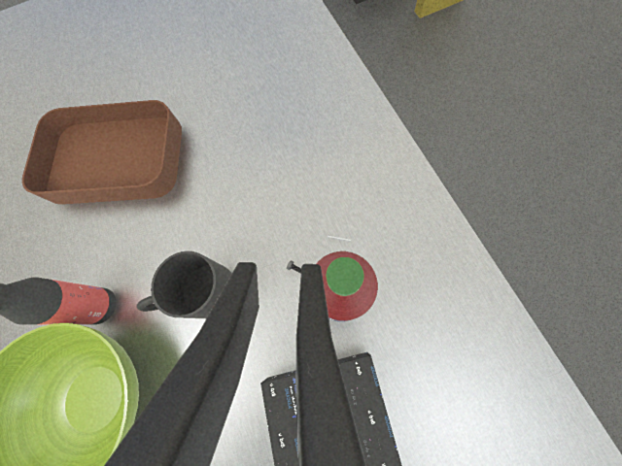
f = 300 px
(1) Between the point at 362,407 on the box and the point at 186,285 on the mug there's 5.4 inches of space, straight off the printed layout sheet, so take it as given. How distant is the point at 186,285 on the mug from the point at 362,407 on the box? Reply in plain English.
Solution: I'll go with the given 5.4 inches.
